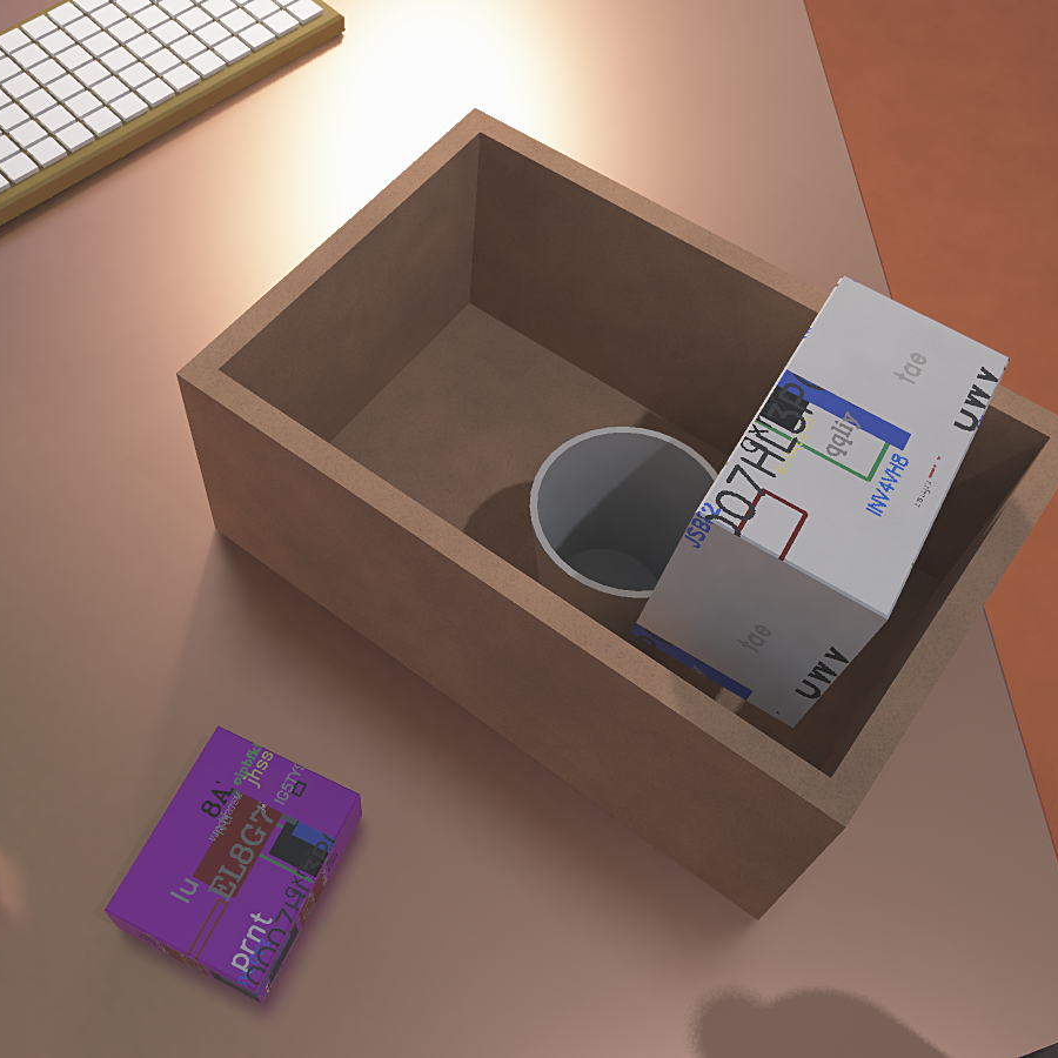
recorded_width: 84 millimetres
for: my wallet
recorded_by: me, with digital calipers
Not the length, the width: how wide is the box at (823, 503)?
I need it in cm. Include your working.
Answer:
Distance ~ 41.6 cm
Endpoints: (735, 450), (919, 552)
Span in the image = sqrt((919 - 735)**2 + (552 - 450)**2) = 210 px
Focal length ~ 1260 px
Real span = distance * span in the image / focal length = 41.6 * 210 / 1260 = 6.9 cm
